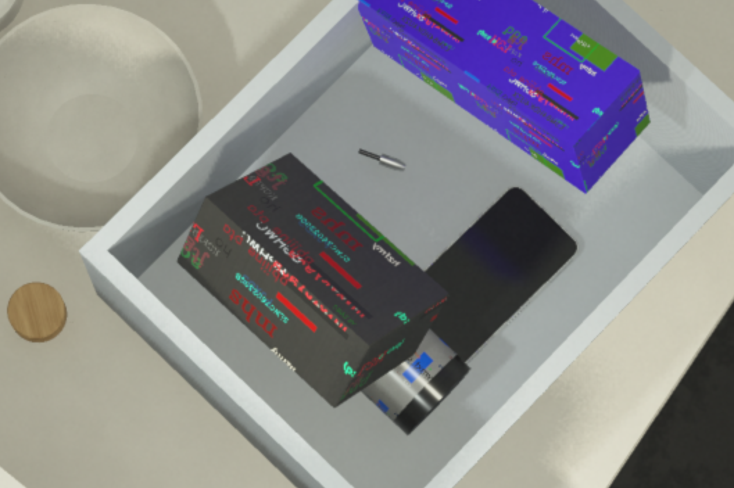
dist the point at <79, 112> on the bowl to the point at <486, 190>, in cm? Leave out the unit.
32
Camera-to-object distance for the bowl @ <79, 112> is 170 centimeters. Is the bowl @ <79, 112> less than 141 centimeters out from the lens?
no
